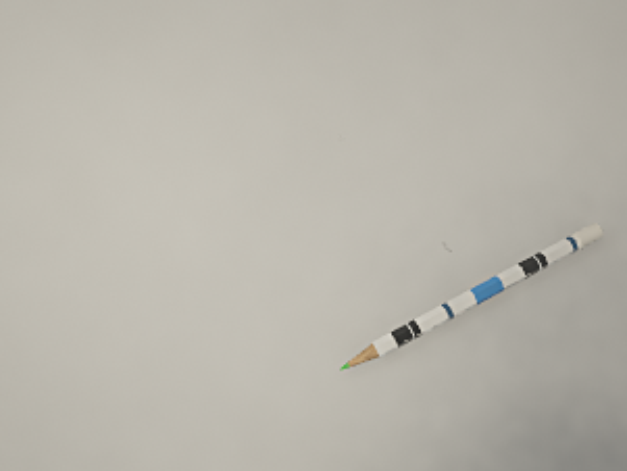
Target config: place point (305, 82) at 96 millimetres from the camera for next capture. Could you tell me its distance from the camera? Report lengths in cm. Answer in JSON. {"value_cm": 20.8}
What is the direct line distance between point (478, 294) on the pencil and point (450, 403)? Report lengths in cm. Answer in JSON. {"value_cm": 5.1}
